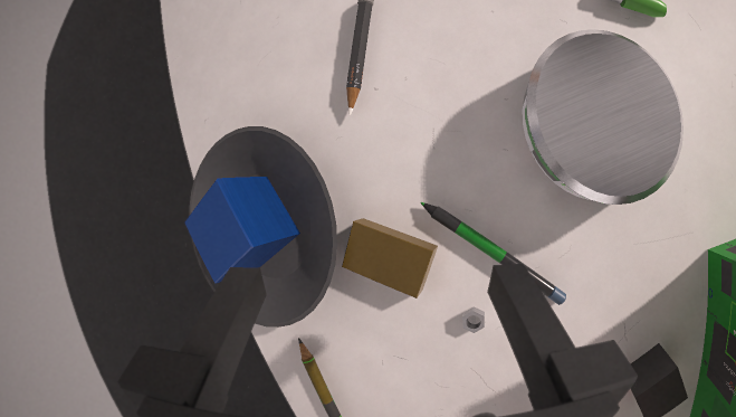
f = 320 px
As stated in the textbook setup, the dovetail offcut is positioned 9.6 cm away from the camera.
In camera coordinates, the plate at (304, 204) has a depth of 21.1 cm.
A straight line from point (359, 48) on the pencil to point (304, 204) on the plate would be 10.7 cm long.
